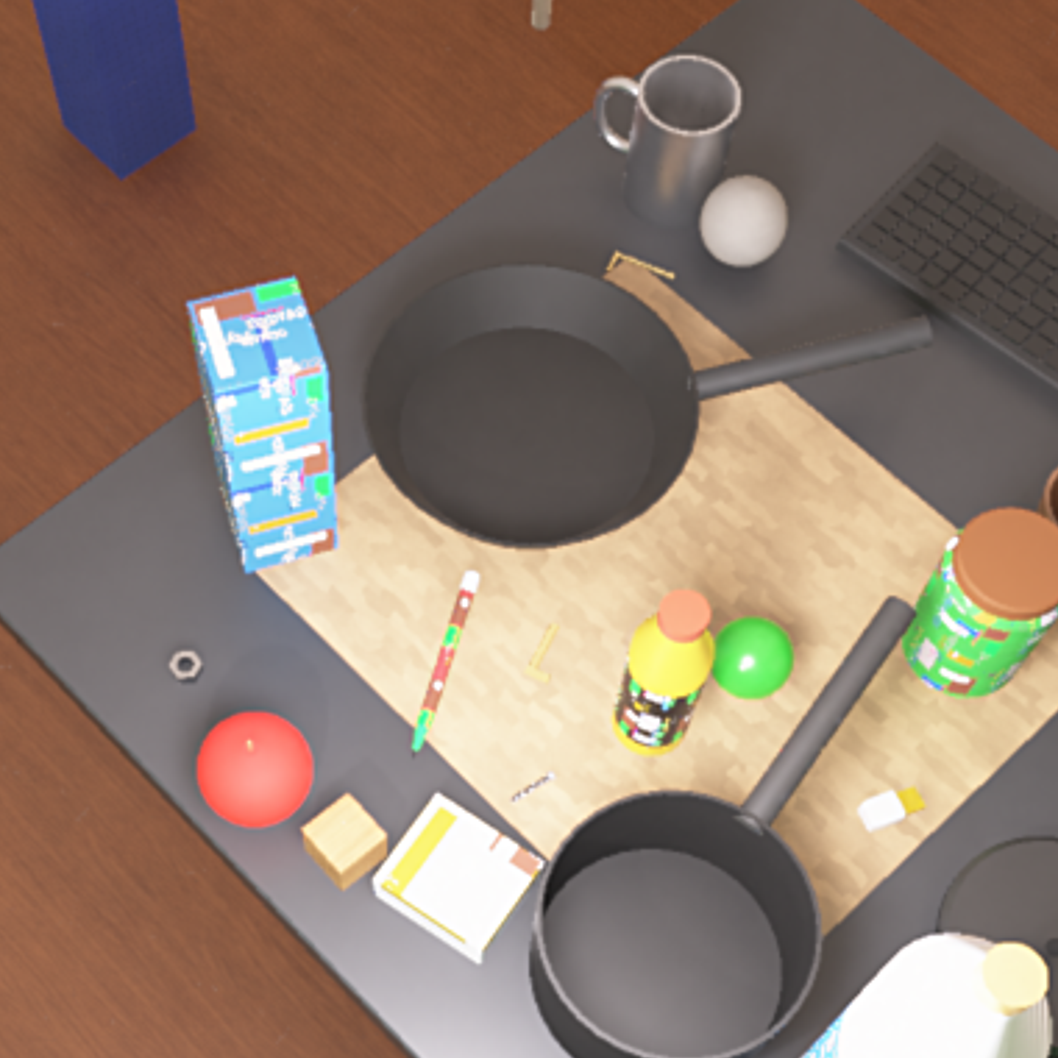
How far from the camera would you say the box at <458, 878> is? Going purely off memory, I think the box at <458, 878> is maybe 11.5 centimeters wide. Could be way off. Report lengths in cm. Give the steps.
Actual span ≈ 8.4 cm
Edges: (405, 842), (514, 914)
Span in pixels = sqrt((514 - 405)^2 + (914 - 842)^2) = 131 px
Focal length ≈ 1730 px
Depth = focal length * actual span / span in pixels = 1730 * 8.4 / 131 = 110.9 cm
